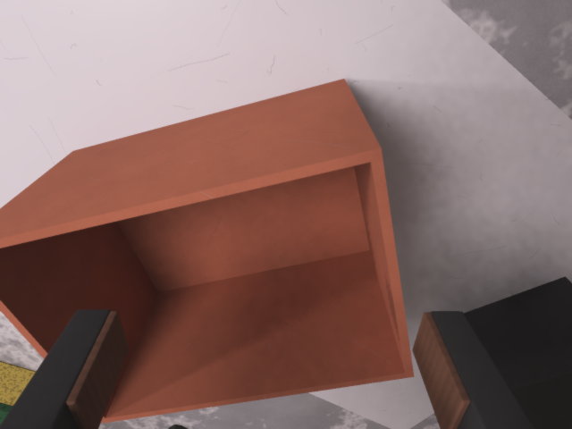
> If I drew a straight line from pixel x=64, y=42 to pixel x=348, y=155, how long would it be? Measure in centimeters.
14
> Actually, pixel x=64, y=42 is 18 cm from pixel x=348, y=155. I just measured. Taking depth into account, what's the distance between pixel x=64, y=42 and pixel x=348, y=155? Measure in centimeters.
18
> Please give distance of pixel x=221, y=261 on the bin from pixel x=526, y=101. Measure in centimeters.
22.3
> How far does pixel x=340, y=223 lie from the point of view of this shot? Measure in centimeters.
26.7
